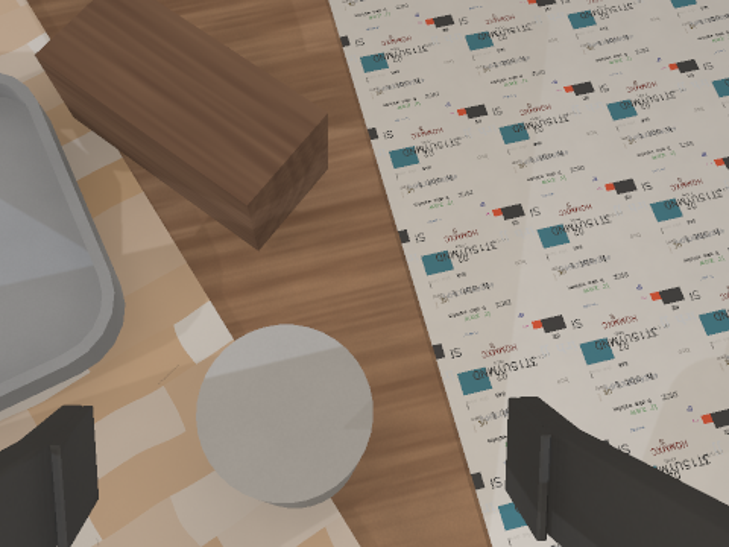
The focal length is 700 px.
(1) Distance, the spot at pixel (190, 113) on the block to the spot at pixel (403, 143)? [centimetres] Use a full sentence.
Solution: Going straight from the spot at pixel (190, 113) on the block to the spot at pixel (403, 143) covers 98.2 centimeters.
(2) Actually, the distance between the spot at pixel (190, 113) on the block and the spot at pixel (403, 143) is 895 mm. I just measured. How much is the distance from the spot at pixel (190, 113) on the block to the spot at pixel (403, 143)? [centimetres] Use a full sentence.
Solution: In the real scene, the spot at pixel (190, 113) on the block and the spot at pixel (403, 143) are separated by 89.5 centimeters, point to point.
